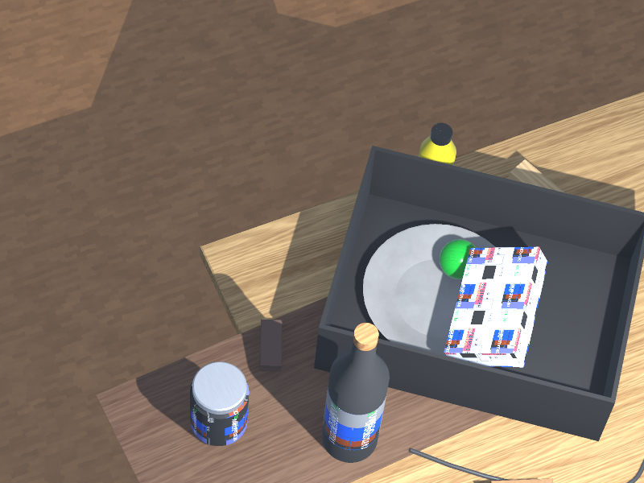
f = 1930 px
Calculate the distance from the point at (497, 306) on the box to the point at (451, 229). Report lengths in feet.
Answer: about 0.6 feet
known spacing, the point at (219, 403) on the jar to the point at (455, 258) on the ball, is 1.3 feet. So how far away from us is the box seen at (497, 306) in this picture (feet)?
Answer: about 8.1 feet
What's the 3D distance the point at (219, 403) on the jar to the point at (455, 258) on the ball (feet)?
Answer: 1.3 feet
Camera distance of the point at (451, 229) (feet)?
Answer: about 8.6 feet
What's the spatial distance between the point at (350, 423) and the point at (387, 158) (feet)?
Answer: about 1.3 feet
